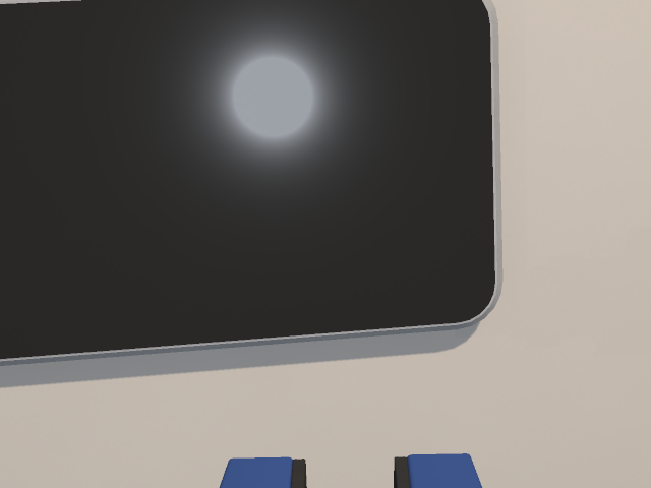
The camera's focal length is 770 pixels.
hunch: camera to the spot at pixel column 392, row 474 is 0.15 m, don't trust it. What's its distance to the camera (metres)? 0.169 m
